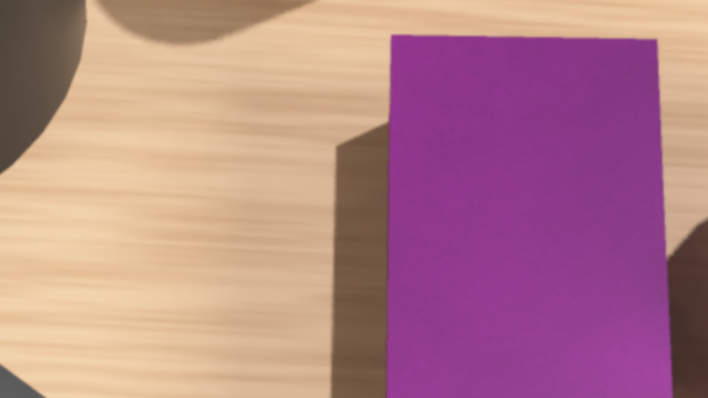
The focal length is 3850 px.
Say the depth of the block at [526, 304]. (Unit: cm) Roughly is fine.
57 centimetres
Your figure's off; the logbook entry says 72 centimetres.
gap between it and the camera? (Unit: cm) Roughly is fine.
72 centimetres
